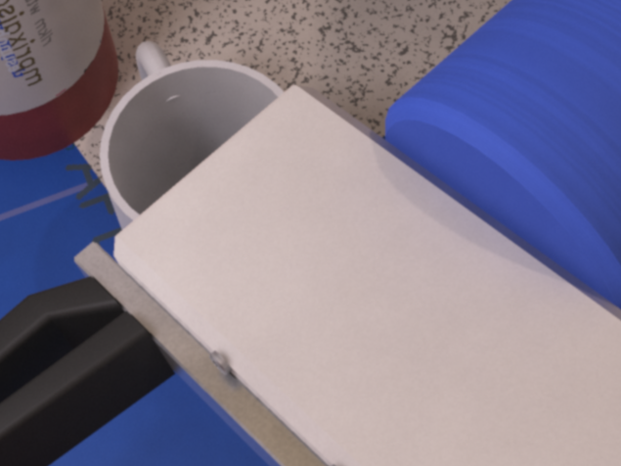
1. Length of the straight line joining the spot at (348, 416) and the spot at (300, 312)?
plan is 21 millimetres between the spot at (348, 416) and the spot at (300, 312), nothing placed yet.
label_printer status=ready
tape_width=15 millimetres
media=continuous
24 millimetres.
